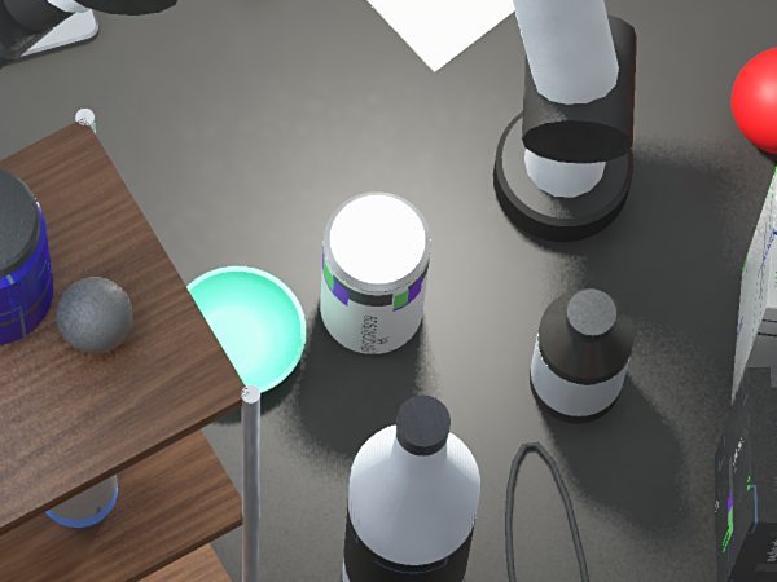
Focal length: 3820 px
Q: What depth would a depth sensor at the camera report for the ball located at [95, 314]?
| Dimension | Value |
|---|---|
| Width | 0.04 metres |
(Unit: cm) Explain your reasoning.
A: Real span ≈ 4.0 cm (given)
Edges: (67, 341), (121, 287)
Span in pixels = √((121 − 67)² + (341 − 287)²) = 76 px
Distance from the camera = focal length × real span / span in pixels = 3820 × 4.0 / 76 = 201.1 cm
